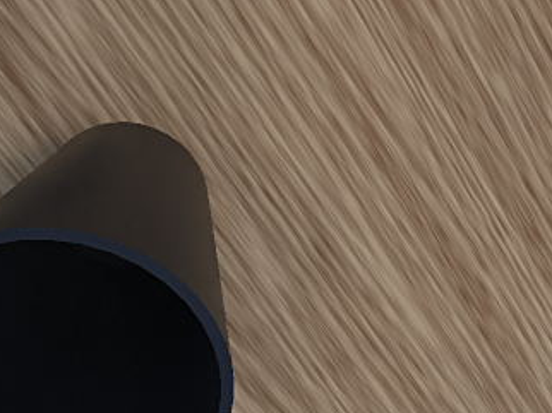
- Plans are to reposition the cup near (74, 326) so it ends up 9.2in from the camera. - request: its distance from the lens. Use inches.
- roughly 9.8in
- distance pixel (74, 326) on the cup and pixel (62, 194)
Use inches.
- roughly 3.1in
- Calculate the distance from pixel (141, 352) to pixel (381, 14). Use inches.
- roughly 5.2in
